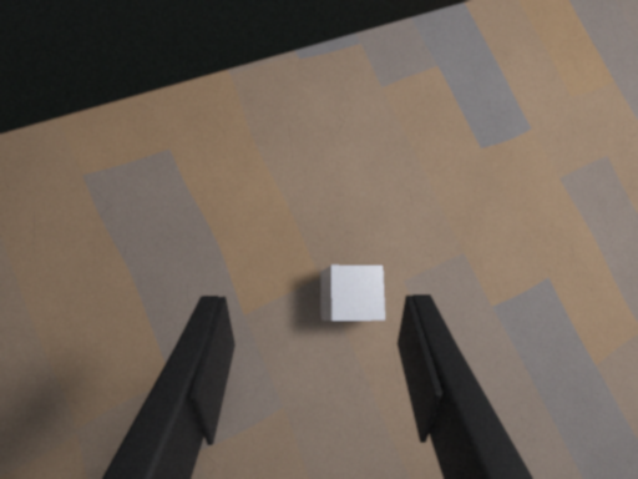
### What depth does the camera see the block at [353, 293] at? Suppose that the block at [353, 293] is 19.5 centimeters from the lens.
19.5 centimeters

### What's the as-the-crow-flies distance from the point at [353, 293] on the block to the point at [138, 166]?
about 14.5 centimeters

